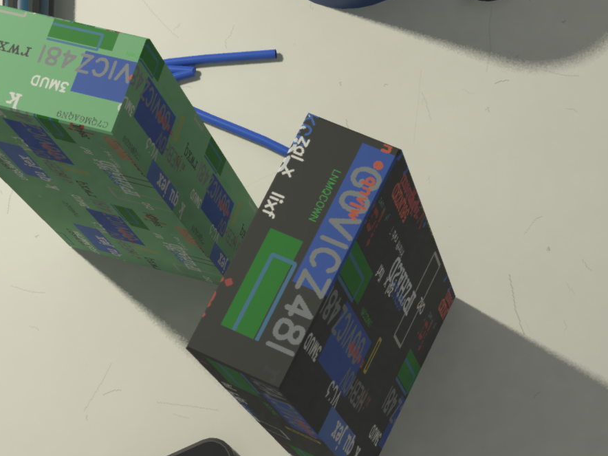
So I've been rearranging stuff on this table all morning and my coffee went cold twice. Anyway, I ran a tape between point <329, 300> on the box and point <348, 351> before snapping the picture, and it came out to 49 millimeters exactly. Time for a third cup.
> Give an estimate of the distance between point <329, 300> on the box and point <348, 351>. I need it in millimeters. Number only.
49
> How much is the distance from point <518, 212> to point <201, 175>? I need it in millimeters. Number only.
147
